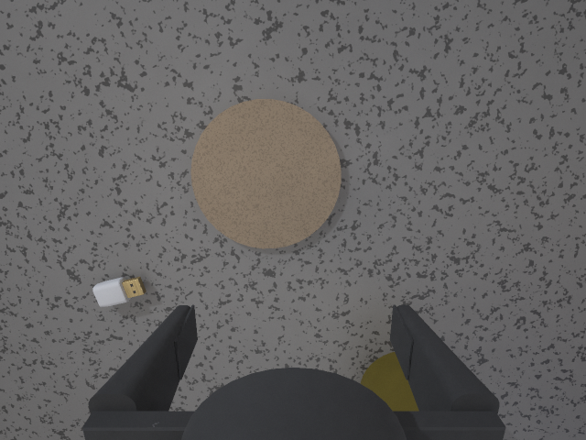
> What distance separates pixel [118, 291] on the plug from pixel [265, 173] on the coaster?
Roughly 12.8 cm.
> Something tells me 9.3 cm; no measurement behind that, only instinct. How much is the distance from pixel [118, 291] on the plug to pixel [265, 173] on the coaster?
Roughly 12.8 cm.
